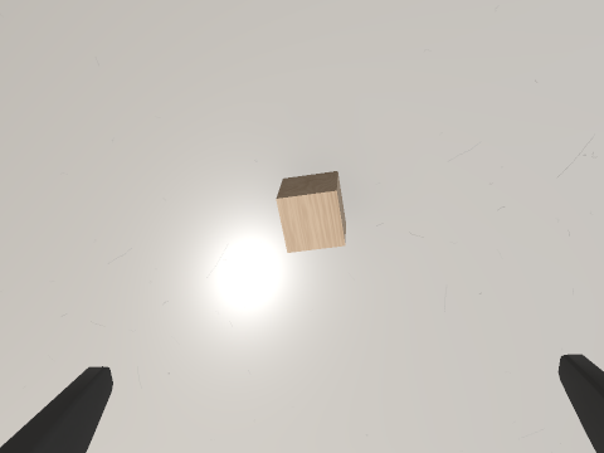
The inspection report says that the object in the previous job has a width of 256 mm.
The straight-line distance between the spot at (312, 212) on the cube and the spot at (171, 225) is 76 mm.
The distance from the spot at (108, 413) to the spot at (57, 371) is 38 mm.
